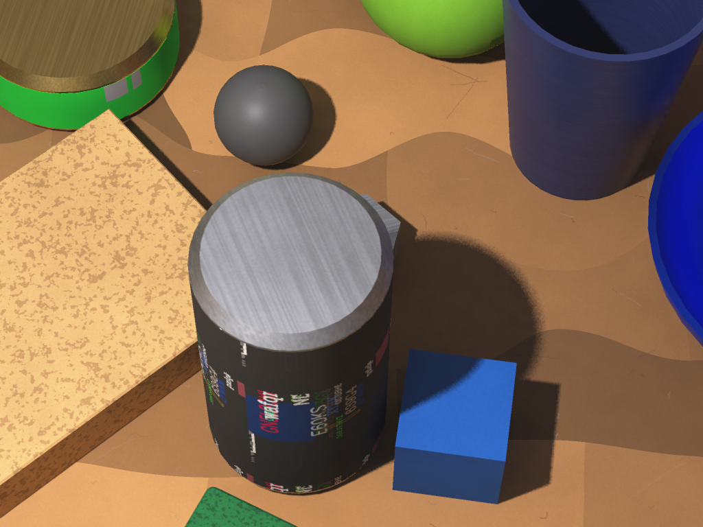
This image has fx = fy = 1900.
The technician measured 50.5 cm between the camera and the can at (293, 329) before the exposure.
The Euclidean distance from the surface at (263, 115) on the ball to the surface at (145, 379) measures 9.9 cm.
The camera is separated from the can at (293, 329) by 50.5 cm.
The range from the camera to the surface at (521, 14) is 56.9 cm.
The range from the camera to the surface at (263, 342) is 50.6 cm.
